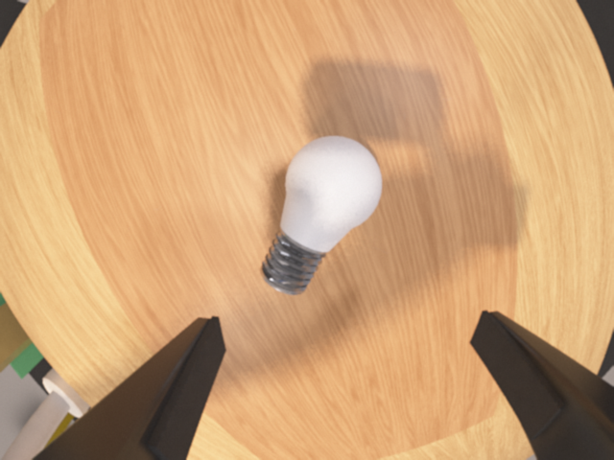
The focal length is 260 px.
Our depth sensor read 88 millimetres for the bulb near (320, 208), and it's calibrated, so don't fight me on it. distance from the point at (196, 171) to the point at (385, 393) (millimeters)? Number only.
199

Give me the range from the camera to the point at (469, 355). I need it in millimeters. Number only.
155

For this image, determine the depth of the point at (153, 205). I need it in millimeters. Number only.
126

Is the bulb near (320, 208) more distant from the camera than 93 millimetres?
No

